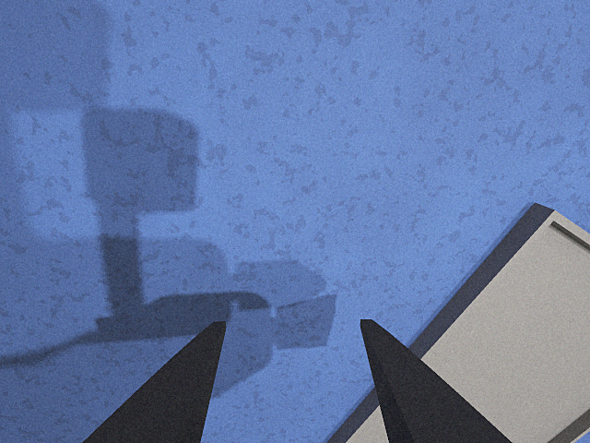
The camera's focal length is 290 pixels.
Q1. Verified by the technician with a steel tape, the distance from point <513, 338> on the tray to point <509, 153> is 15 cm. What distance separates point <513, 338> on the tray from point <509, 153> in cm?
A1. From point <513, 338> on the tray to point <509, 153> it is 15 cm.

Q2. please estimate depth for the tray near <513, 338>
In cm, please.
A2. The tray near <513, 338> sits 22.5 cm from the camera.

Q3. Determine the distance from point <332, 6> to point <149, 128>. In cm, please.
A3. Point <332, 6> and point <149, 128> are 10.1 cm apart.

